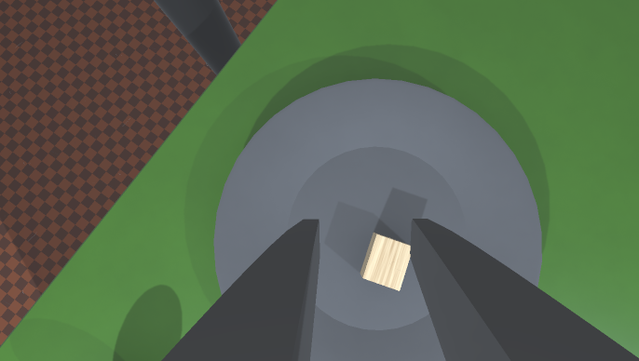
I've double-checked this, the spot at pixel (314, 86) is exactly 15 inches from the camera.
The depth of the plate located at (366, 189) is 14 inches.
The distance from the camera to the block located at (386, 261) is 13 inches.
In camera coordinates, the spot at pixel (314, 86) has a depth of 15 inches.
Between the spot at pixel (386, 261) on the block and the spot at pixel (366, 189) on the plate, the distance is 3 inches.
